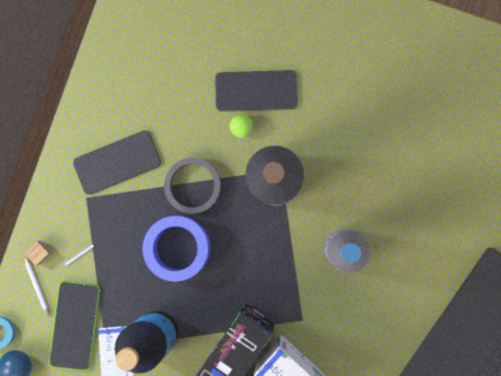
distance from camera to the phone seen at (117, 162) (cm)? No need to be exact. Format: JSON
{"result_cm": 164}
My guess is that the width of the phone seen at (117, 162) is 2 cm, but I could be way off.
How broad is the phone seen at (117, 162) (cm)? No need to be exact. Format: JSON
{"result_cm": 7}
